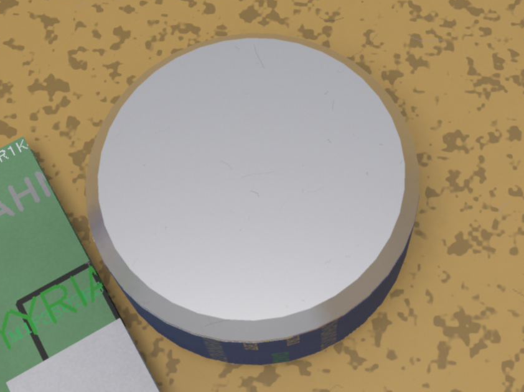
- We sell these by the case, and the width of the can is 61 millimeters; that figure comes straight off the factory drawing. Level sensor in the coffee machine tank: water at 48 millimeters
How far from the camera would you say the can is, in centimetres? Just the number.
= 17.4
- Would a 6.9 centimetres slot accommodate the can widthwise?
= Yes
